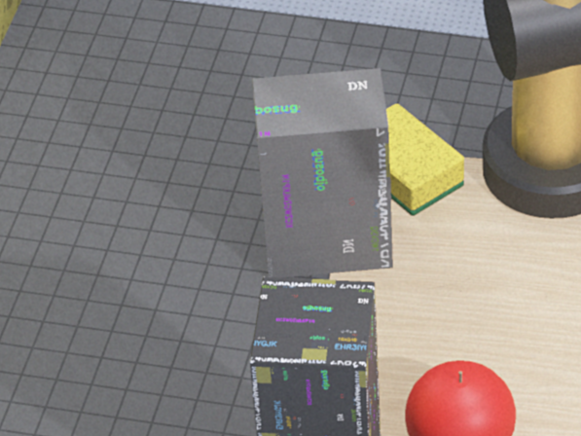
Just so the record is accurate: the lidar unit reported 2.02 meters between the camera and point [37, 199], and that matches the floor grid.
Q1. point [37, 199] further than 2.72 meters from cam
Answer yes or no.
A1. no

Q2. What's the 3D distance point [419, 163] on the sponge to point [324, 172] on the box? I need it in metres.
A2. 0.14 meters

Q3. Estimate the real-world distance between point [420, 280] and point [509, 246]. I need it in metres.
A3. 0.08 meters

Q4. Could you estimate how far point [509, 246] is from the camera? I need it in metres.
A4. 1.95 meters

